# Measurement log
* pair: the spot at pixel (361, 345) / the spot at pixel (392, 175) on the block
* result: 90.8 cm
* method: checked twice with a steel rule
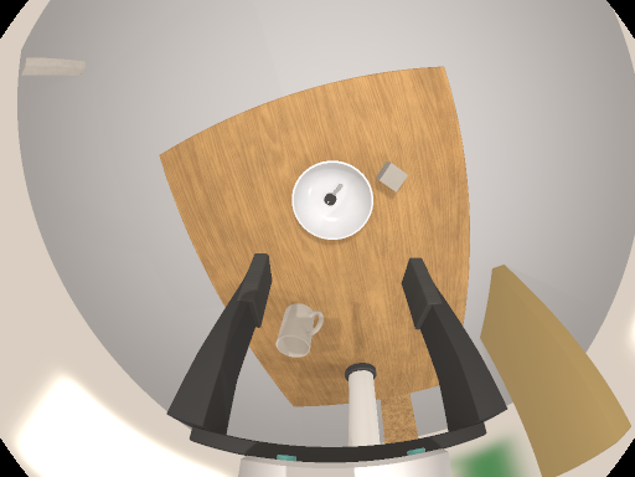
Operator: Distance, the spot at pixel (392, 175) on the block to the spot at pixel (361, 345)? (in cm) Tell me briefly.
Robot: 90.8 cm, going by the figure you gave.
